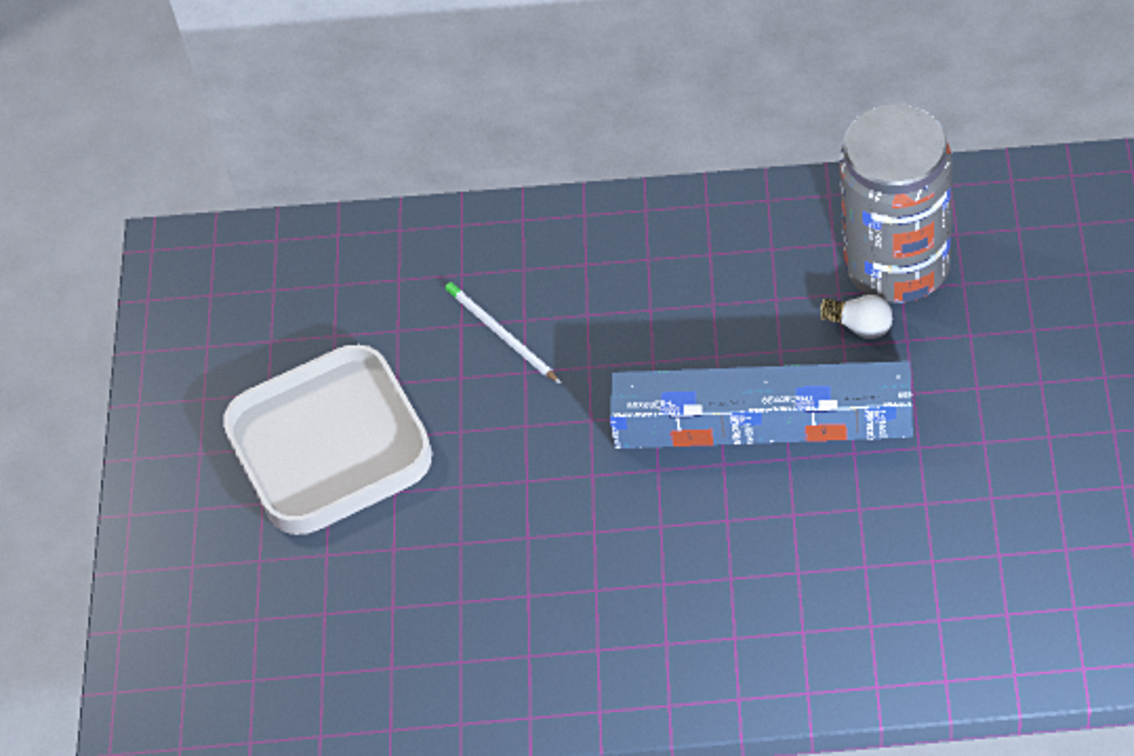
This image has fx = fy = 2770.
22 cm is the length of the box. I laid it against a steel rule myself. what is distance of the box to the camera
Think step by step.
True span ≈ 22.0 cm (given)
Opposite edges: (610, 410), (909, 399)
Apparent span = sqrt((909 - 610)^2 + (410 - 399)^2) = 299 px
Distance from the camera = focal length * true span / apparent span = 2770 * 22.0 / 299 = 203.8 cm
